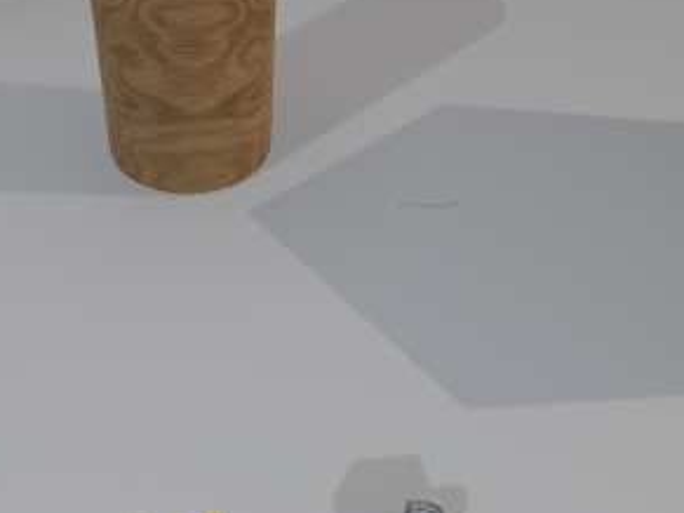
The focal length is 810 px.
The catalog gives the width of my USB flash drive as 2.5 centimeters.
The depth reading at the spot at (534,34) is 23 centimeters.
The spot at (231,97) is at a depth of 16 centimeters.
